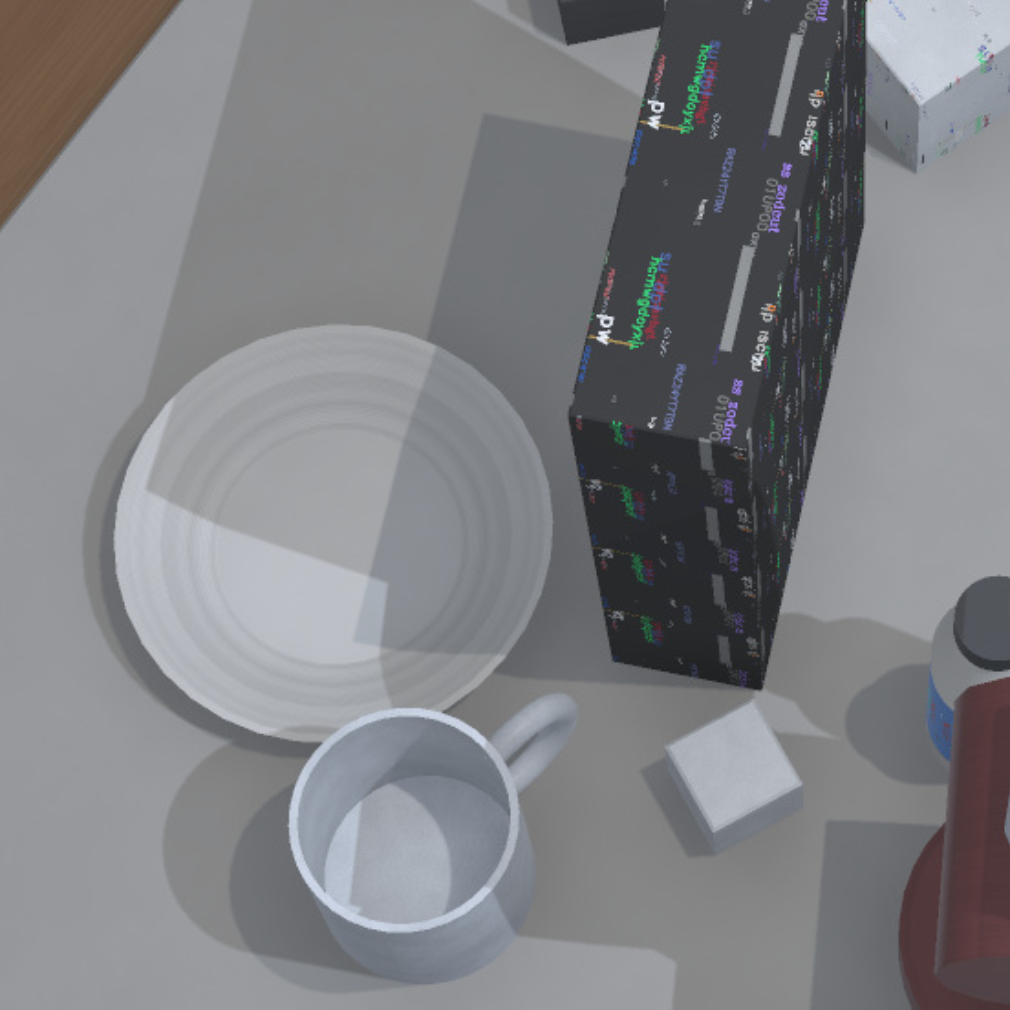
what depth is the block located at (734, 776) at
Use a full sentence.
Seen from the camera, the block located at (734, 776) lies at a depth of 5.1 ft.
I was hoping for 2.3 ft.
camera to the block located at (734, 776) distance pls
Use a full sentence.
The z-distance from the camera to the block located at (734, 776) is 5.1 ft.
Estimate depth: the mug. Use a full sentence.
Along the camera's viewing axis, the mug is 5.2 ft out.
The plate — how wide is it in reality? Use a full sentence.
For the plate, the width is 0.5 ft.
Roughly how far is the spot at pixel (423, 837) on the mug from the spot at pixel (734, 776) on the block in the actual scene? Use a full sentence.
The direct distance between the spot at pixel (423, 837) on the mug and the spot at pixel (734, 776) on the block works out to 0.4 ft.
